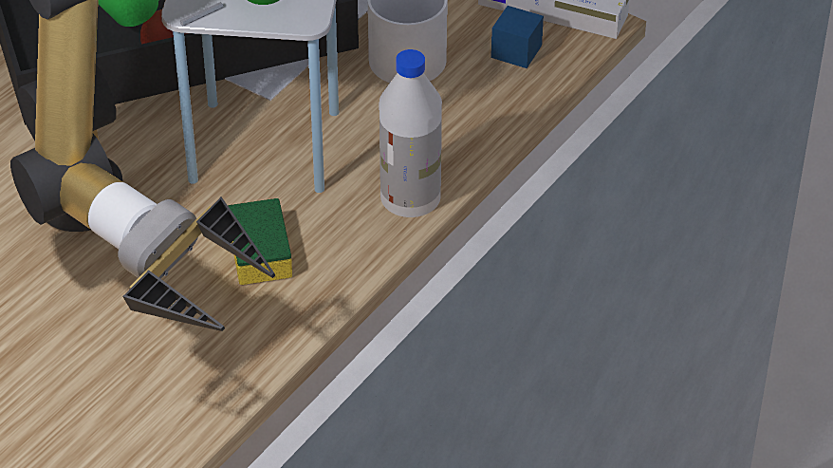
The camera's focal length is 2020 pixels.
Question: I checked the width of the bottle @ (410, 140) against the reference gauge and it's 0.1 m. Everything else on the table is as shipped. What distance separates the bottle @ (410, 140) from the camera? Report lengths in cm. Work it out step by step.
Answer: True size = 10.0 cm, as given
Endpoints: (379, 133), (440, 133)
Size in pixels = 440 - 379 = 61 px
Depth = focal length * true size / size in pixels = 2020 * 10.0 / 61 = 331.1 cm
